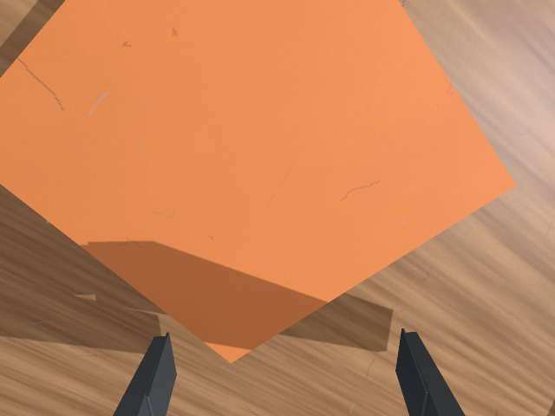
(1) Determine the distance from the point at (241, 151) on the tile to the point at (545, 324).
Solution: Around 9.8 cm
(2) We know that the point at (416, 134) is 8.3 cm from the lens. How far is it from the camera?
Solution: 8.3 cm
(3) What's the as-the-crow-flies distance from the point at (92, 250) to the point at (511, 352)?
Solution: Around 11.8 cm
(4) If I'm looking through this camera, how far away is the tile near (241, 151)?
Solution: Around 8.5 cm
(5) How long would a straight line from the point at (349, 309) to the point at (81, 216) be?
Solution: Around 7.1 cm
